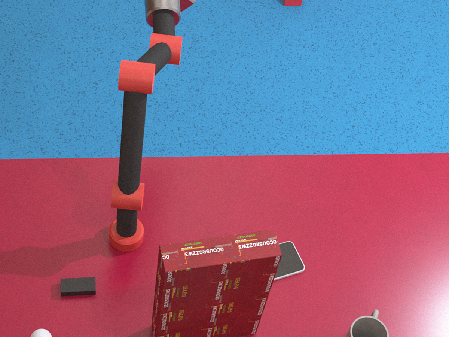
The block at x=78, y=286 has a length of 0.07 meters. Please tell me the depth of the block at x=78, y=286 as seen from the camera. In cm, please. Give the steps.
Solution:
True size ≈ 7.0 cm (given)
Opposite edges: (60, 287), (95, 285)
Size in the image = sqrt((95 - 60)^2 + (287 - 285)^2) = 35 px
Focal length ≈ 840 px
Depth = focal length * true size / size in the image = 840 * 7.0 / 35 = 168.0 cm
